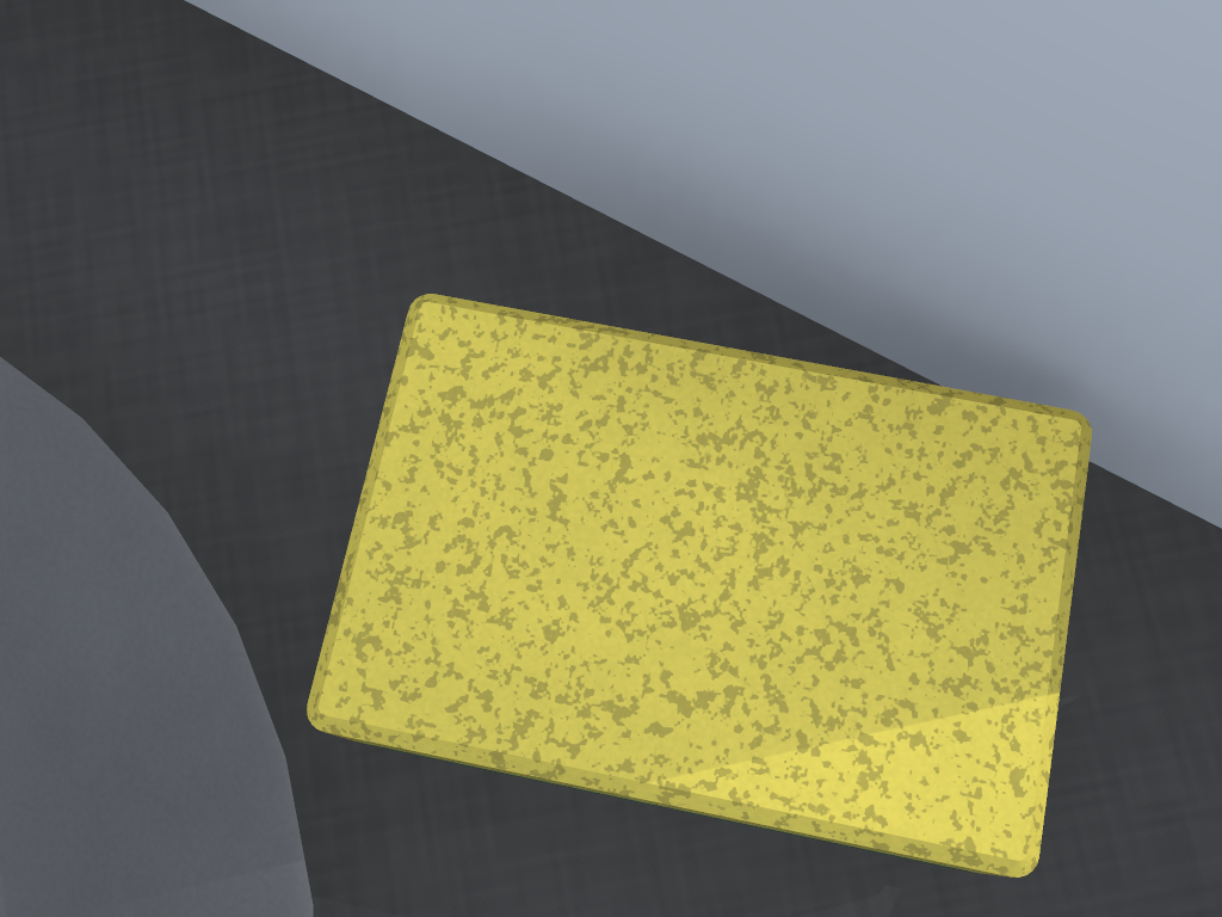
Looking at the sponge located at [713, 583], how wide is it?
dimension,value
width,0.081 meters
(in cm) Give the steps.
Actual span ~ 8.1 cm (given)
Answer: 8.1 cm
